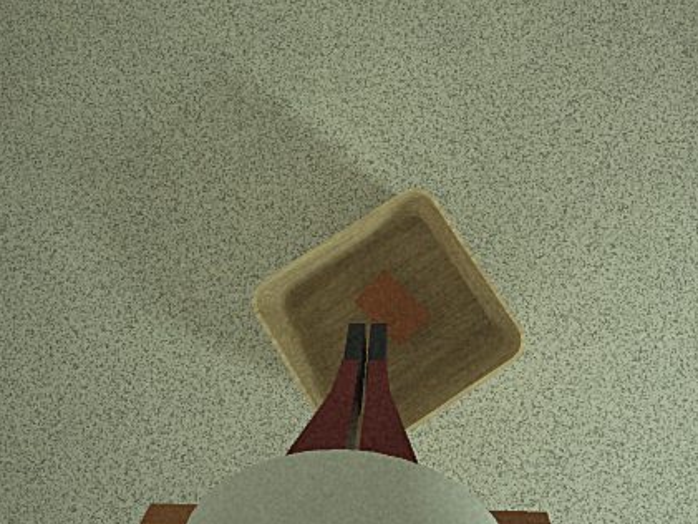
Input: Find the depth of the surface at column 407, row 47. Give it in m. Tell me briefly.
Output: About 0.331 m.
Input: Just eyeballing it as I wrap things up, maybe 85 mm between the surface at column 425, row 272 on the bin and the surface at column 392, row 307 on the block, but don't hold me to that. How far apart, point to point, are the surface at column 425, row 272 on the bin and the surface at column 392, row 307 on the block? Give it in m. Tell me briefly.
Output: It comes to 0.035 m.
